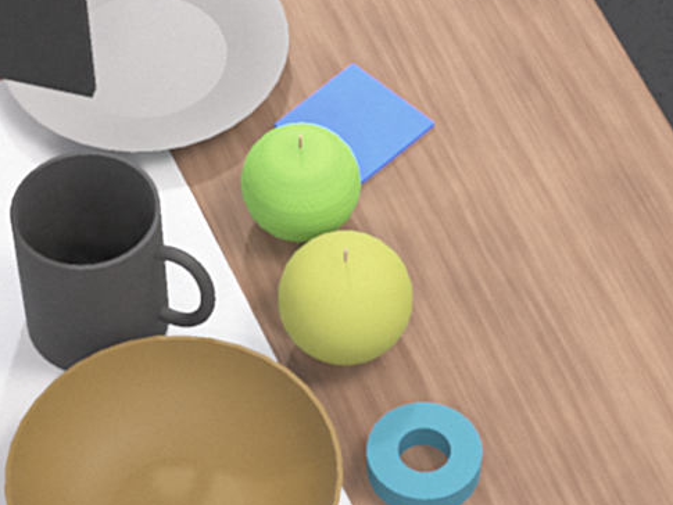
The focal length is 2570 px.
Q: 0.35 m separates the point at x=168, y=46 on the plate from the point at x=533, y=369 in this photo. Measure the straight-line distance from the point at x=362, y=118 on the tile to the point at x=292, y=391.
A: 0.25 m.
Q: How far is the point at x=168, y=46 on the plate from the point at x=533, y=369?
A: 0.35 m.
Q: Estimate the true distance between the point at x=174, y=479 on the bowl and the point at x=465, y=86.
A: 0.36 m.
